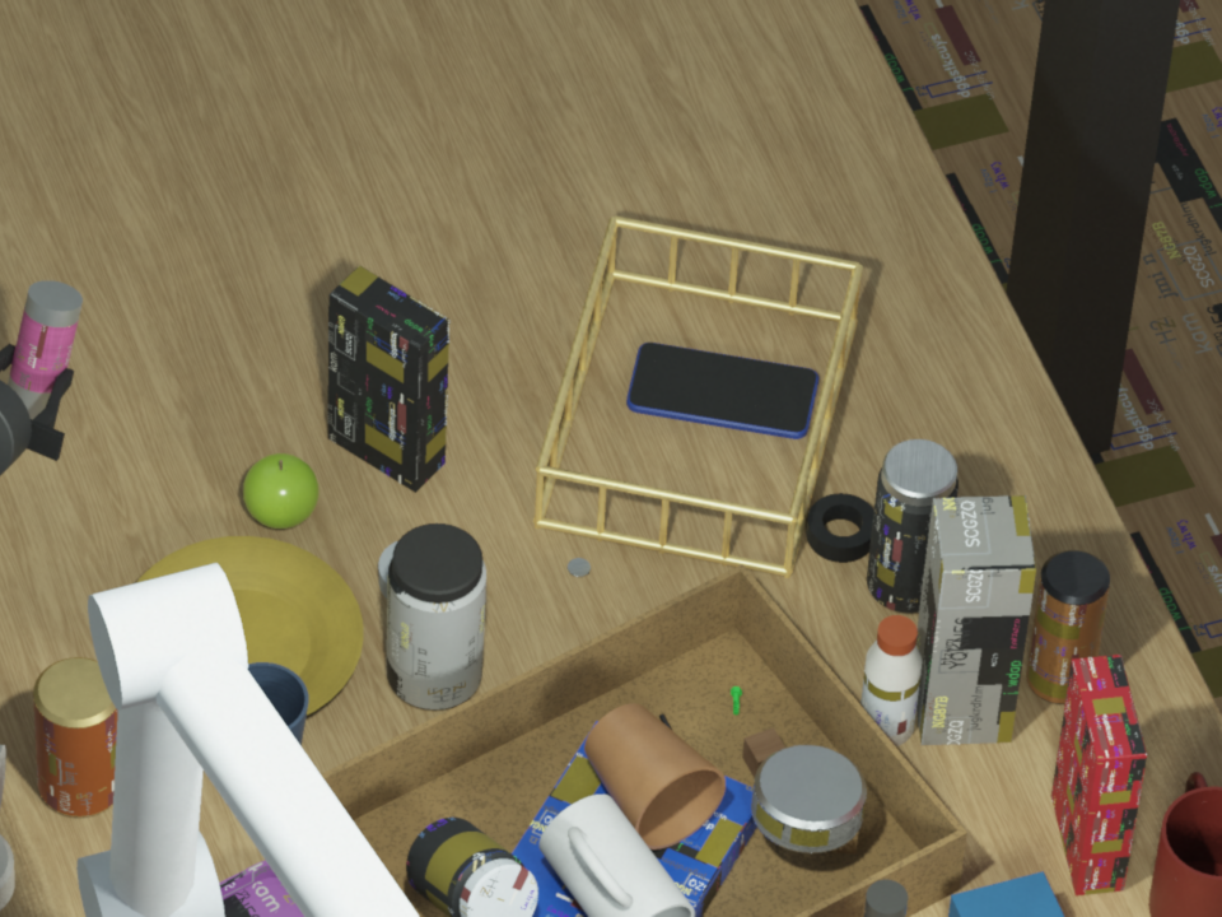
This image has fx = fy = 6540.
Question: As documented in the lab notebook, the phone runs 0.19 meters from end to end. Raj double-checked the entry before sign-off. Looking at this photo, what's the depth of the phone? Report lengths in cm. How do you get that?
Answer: Physical span ≈ 19.0 cm (as stated)
Endpoints: (633, 375), (812, 405)
Span in pixels = √((812 - 633)² + (405 - 375)²) = 181 px
Distance = focal length × physical span / span in pixels = 6540 × 19.0 / 181 = 686.5 cm
